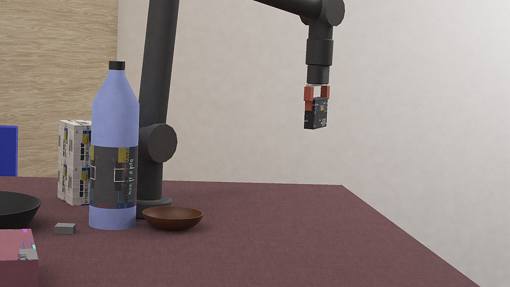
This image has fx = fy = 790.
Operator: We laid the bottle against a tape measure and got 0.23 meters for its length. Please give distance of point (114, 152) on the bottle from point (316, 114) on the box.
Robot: 0.48 meters
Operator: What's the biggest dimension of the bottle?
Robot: 0.23 meters
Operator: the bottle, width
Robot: 0.06 meters
